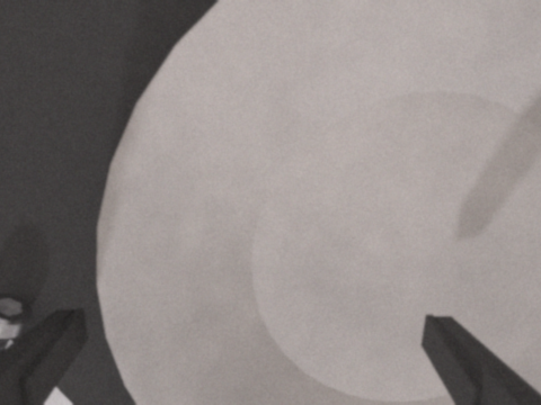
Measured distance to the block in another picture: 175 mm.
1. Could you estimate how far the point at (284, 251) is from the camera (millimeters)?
112 mm
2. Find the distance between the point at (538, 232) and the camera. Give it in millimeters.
115 mm
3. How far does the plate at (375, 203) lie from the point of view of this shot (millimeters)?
110 mm
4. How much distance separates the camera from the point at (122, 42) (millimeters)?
100 mm
